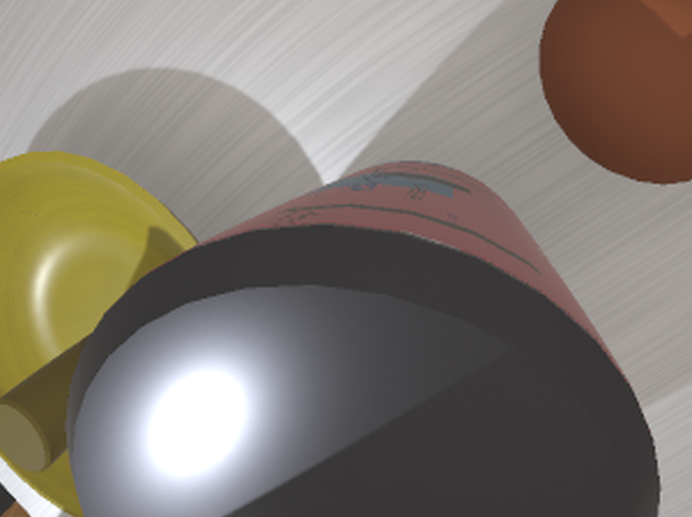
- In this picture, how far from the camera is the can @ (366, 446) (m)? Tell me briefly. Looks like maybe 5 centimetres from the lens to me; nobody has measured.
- Estimated at 0.043 m.
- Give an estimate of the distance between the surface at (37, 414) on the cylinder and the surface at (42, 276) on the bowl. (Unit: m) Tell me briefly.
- I'd say 0.08 m.
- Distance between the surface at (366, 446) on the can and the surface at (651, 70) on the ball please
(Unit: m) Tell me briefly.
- It comes to 0.084 m.
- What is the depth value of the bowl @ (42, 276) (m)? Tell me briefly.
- 0.175 m.
